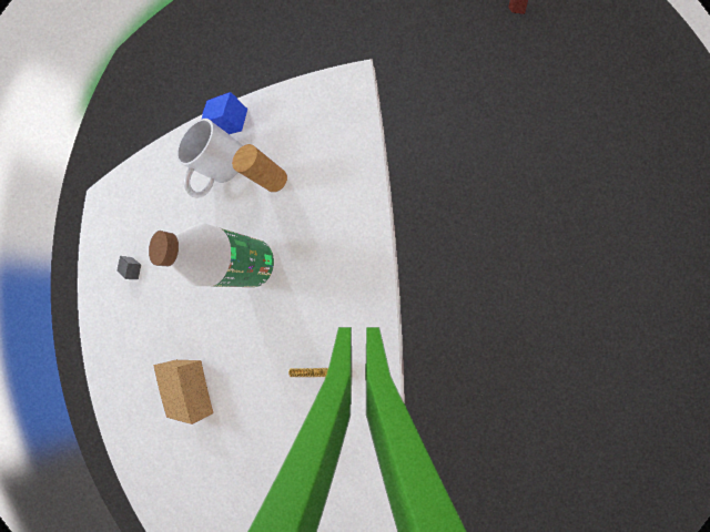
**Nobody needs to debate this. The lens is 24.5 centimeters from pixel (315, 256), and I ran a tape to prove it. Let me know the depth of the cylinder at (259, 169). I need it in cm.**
21.3 cm

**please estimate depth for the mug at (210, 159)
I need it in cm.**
23.1 cm

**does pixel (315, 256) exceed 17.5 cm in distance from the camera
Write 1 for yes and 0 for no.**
1

